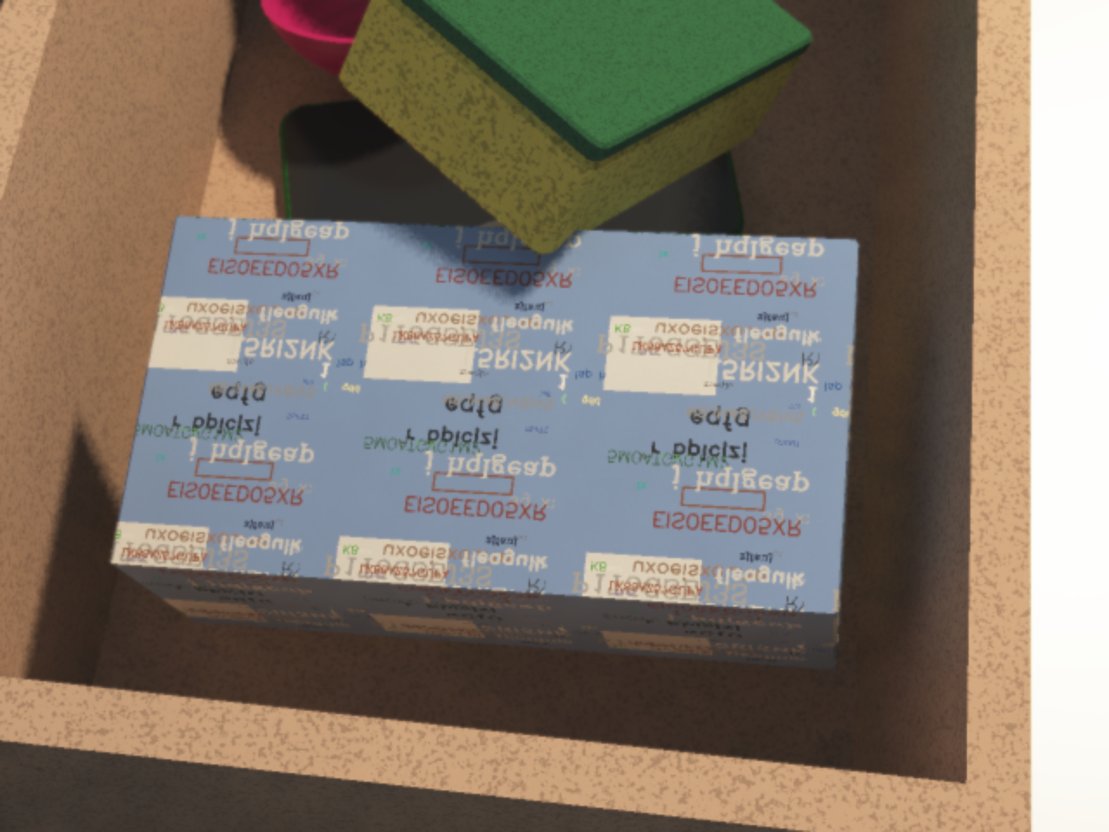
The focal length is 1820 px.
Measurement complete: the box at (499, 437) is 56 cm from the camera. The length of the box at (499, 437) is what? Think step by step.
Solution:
Depth = 56.0 cm, as given
Endpoints: (140, 415), (847, 454)
Apparent size = sqrt((847 - 140)^2 + (454 - 415)^2) = 708 px
True size = depth * apparent size / focal length = 56.0 * 708 / 1820 = 21.8 cm
